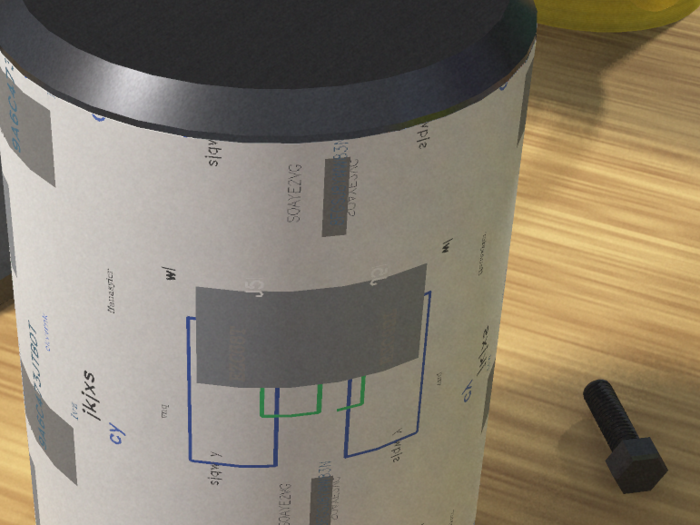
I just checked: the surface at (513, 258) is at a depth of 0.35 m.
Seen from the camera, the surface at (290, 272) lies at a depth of 0.195 m.
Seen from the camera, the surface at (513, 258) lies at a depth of 0.35 m.
